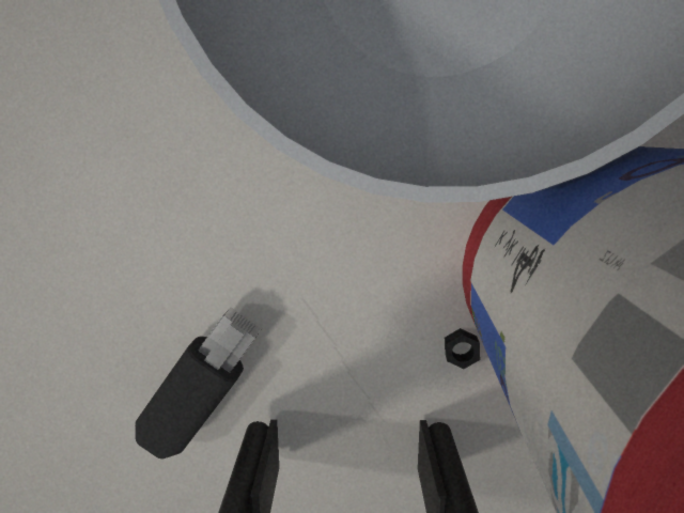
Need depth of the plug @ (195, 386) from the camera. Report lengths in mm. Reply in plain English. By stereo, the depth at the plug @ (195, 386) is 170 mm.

The plug @ (195, 386) has a depth from the camera of 170 mm.

